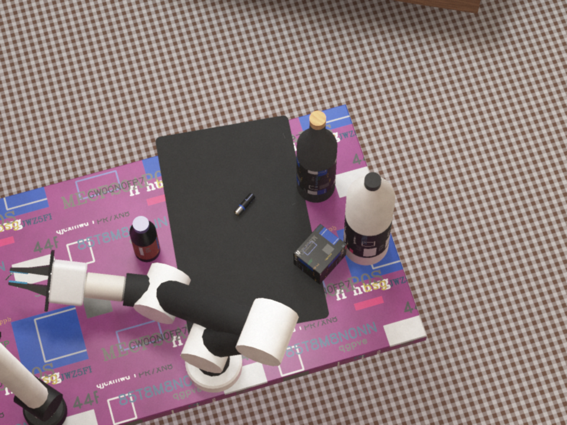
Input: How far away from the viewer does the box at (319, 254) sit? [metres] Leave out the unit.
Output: 2.95
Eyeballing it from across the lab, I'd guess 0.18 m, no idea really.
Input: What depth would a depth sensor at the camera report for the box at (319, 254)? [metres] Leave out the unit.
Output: 2.95
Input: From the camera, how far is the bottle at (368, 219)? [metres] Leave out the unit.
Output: 2.79
